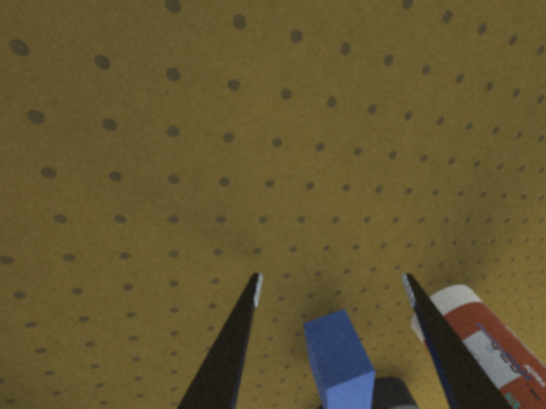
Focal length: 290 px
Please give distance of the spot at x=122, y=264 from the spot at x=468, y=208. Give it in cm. 17.2
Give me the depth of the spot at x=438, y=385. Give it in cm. 30.1
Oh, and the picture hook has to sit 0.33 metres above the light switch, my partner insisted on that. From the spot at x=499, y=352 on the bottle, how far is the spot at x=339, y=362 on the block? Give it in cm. 9.5
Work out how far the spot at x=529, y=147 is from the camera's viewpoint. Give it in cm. 13.7
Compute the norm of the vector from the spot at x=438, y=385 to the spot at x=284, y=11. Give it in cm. 37.8
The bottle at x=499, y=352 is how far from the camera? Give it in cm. 15.4
